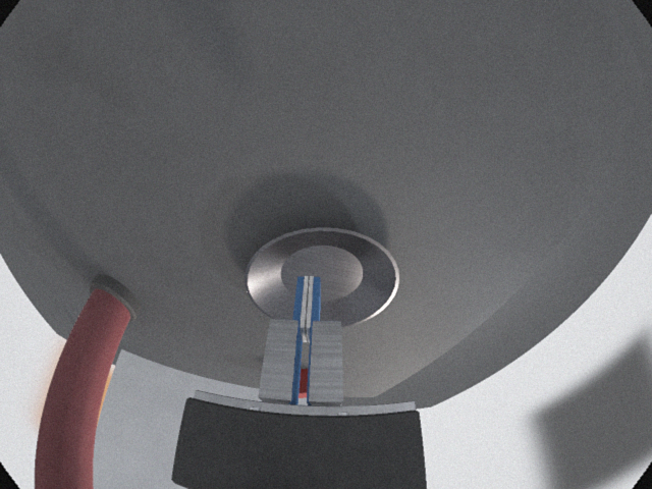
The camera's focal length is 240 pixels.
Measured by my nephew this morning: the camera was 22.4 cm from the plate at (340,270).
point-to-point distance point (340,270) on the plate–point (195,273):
15.1 cm.
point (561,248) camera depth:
134.3 cm.
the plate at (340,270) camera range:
22.4 cm.
